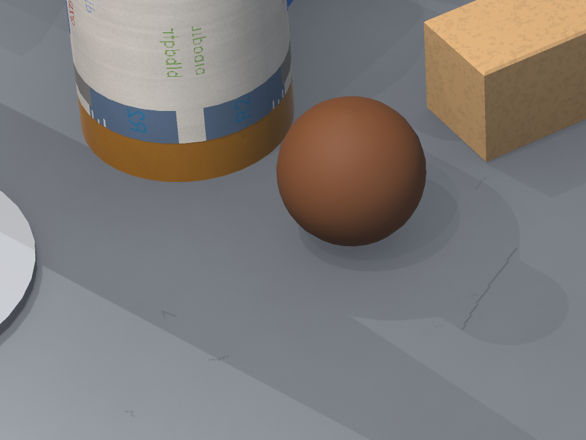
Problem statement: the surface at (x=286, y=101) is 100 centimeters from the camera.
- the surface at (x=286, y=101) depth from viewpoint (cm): 100
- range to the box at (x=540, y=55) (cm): 97.7
